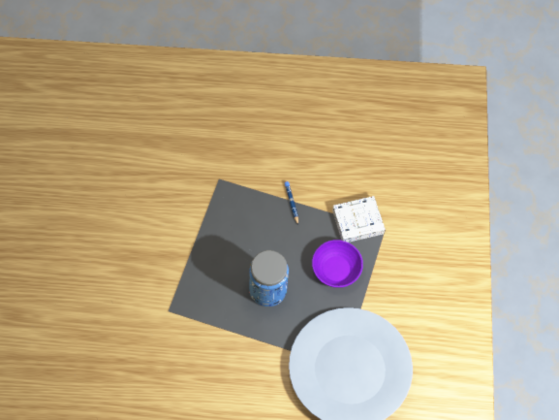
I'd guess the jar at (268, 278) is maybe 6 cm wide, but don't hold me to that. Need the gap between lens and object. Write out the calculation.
Physical size ≈ 7.6 cm
Edges: (249, 278), (287, 278)
Size in the image = 287 − 249 = 38 px
Focal length ≈ 1150 px
Distance from the camera = focal length × physical size / size in the image = 1150 × 7.6 / 38 = 230.0 cm
